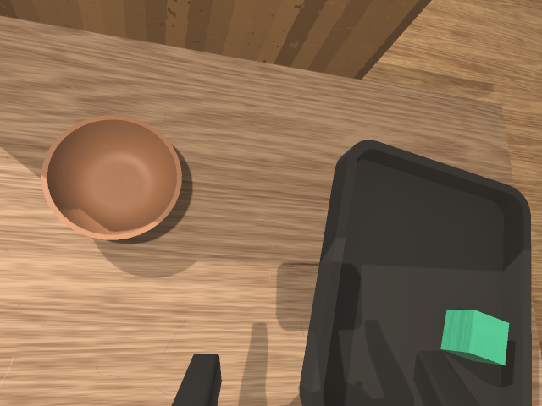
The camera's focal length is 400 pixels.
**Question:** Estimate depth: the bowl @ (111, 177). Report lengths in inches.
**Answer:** 10.6 inches.

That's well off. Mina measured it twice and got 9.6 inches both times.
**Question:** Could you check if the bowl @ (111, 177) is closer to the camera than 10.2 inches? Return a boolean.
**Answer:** True

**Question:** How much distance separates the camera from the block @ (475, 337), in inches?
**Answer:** 10 inches.

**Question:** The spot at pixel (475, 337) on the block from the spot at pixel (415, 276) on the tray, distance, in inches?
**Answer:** 2 inches.

